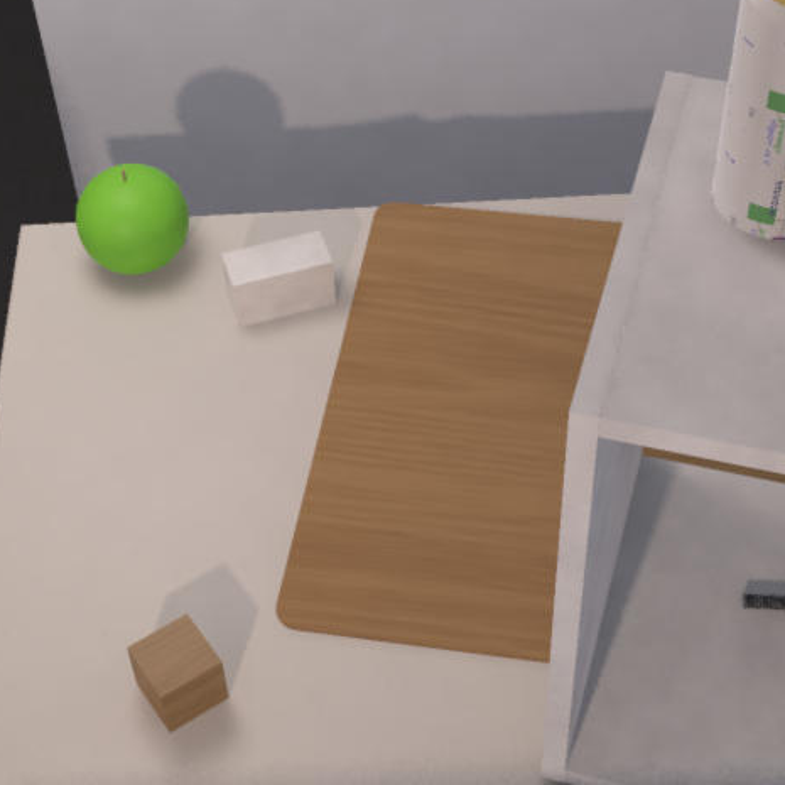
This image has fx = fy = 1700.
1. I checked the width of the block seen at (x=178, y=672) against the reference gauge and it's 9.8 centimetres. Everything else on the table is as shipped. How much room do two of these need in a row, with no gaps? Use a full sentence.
That would be 19.6 centimetres.
